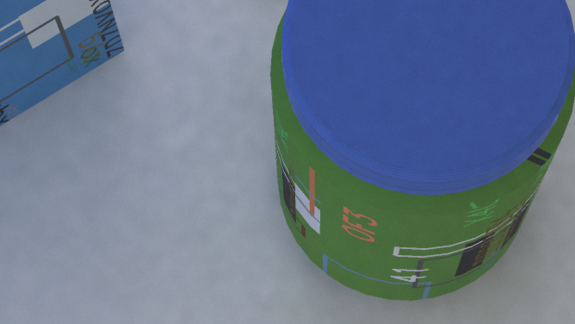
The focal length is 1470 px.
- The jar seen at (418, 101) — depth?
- Around 14.3 inches
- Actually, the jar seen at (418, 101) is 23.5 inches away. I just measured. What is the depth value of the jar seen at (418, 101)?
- 23.5 inches
